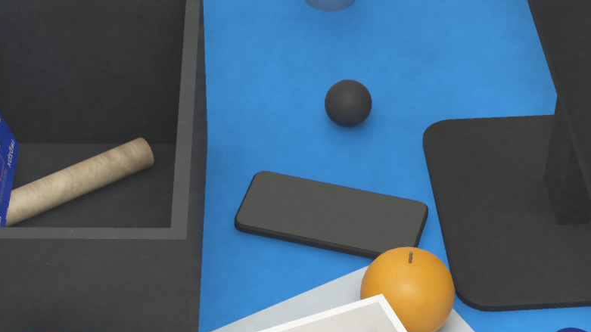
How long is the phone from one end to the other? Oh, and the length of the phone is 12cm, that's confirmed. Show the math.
Real size = 12.0 cm, as given
There's nothing to calculate: the length is 12.0 cm.
